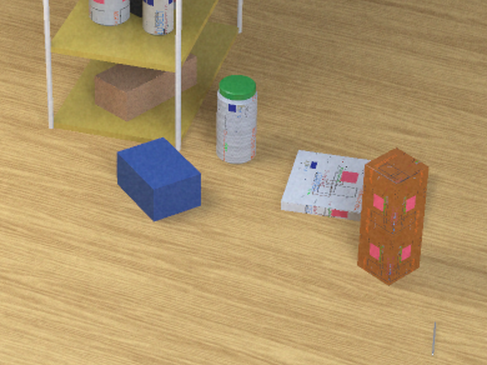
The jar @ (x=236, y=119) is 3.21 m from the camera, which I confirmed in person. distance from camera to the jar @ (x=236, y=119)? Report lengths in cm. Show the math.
Depth ≈ 321.0 cm (from the question)
Answer: 321.0 cm
